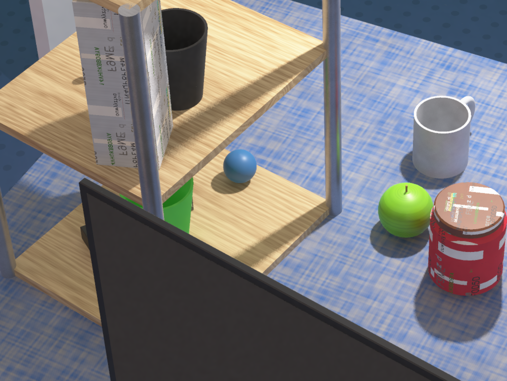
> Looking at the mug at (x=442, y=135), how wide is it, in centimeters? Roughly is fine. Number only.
7
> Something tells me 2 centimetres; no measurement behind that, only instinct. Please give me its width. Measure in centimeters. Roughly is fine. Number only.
7
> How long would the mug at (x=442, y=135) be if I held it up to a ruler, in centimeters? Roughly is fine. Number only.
10
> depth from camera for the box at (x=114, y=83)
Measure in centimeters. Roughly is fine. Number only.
167
